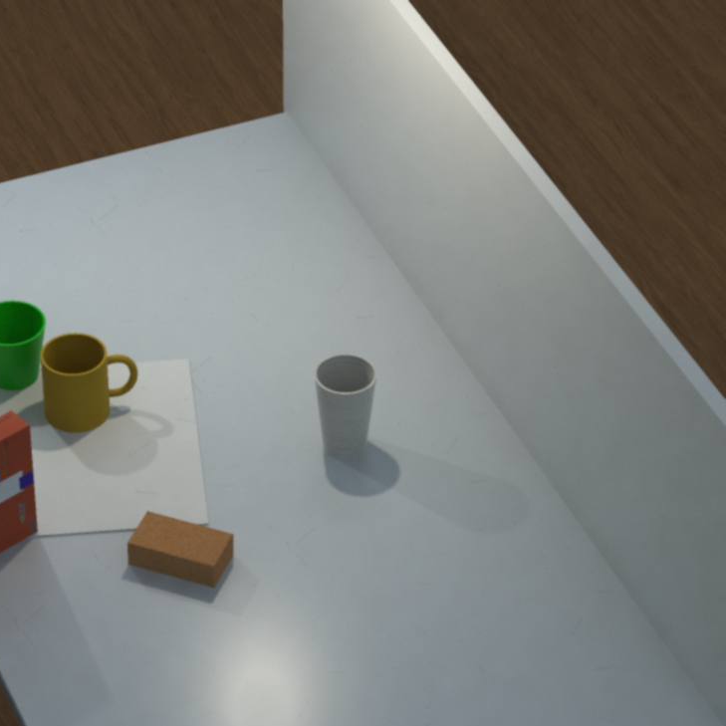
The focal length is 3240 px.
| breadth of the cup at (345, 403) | 6 centimetres |
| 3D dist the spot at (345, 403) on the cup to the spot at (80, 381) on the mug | 32 centimetres |
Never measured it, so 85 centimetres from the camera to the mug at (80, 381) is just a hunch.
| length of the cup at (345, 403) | 13 centimetres |
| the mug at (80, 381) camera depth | 389 centimetres |
